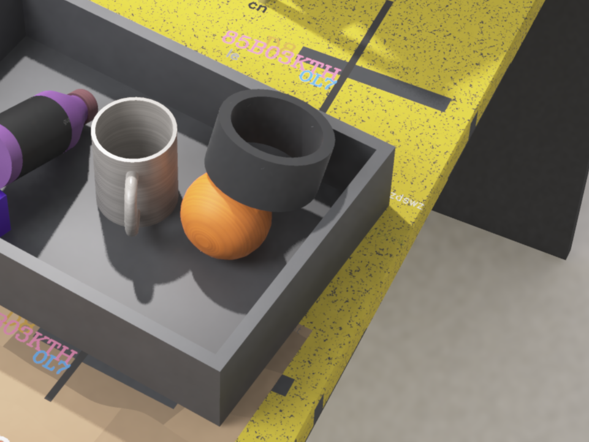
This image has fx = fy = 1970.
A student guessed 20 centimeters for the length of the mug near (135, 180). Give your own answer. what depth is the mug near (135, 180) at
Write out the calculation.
Actual size ~ 11.4 cm
Endpoints: (133, 97), (137, 233)
Apparent size = sqrt((137 - 133)**2 + (233 - 97)**2) = 136 px
Distance from the camera = focal length * actual size / apparent size = 1970 * 11.4 / 136 = 165.1 cm
